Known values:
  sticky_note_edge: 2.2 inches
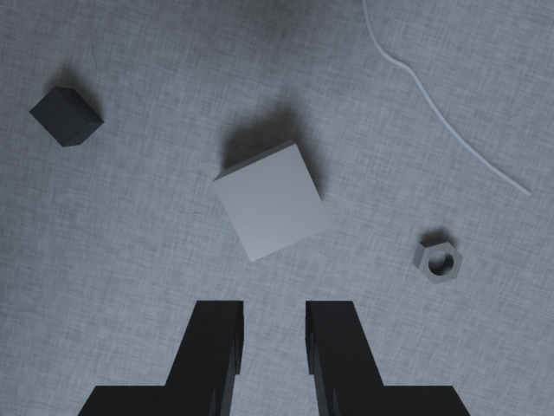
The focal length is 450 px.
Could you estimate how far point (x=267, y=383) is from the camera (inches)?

~12.5 inches

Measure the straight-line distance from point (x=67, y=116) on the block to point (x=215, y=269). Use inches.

~5.1 inches

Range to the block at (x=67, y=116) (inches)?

~10 inches

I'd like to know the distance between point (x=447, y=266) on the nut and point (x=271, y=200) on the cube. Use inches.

~5.3 inches

